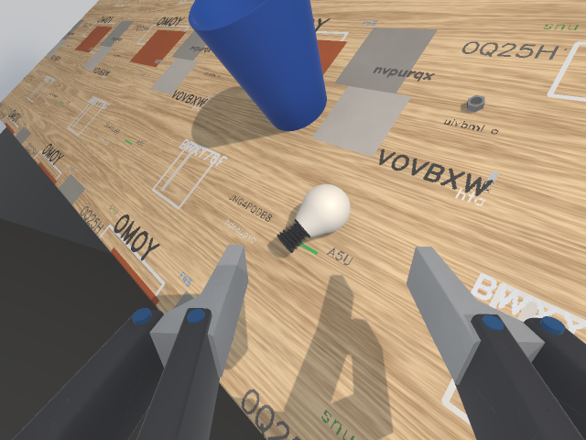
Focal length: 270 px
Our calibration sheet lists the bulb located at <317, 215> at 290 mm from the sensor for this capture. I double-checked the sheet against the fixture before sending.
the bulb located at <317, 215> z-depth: 290 mm.
